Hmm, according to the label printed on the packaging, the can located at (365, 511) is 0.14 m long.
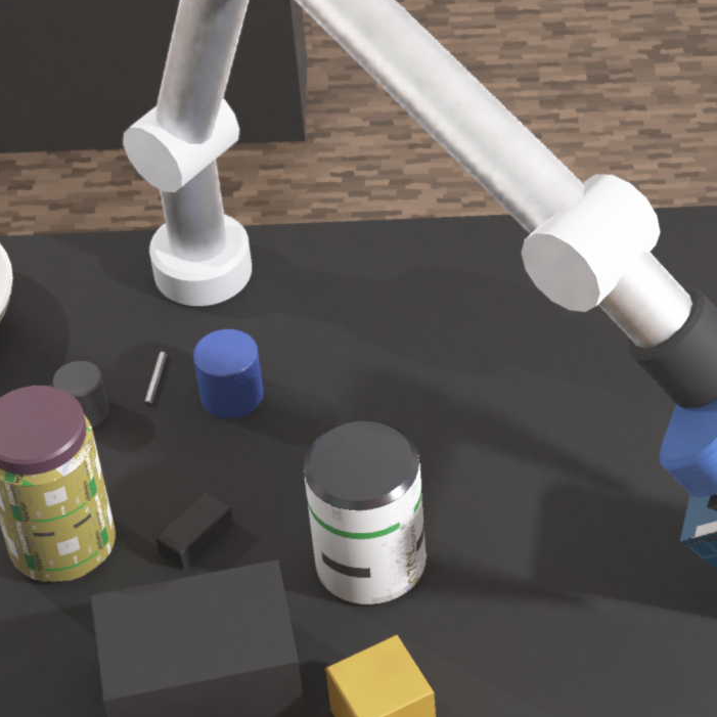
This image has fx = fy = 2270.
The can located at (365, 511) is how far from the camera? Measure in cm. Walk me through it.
True size ≈ 14.0 cm (as stated)
Endpoints: (358, 420), (371, 604)
Apparent size = √((371 − 358)² + (604 − 420)²) = 184 px
Depth = focal length × true size / apparent size = 2270 × 14.0 / 184 = 172.7 cm
